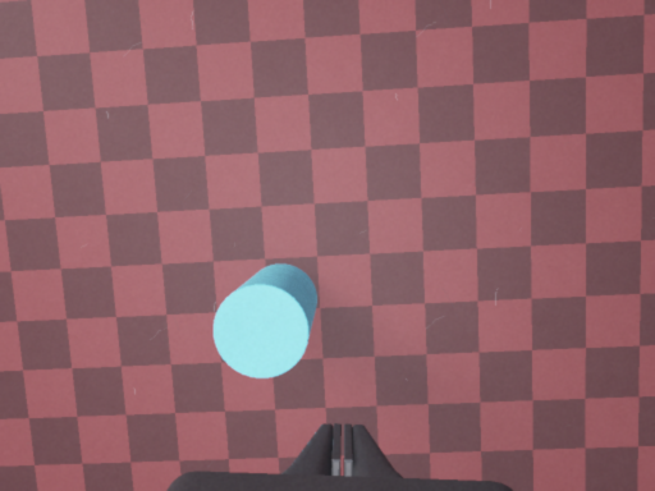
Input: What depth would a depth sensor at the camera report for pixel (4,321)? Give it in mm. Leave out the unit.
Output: 341
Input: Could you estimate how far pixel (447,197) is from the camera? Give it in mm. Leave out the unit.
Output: 321
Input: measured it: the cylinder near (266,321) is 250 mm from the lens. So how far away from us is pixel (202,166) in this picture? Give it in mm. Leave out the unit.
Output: 330
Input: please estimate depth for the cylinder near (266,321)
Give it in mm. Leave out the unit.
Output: 250
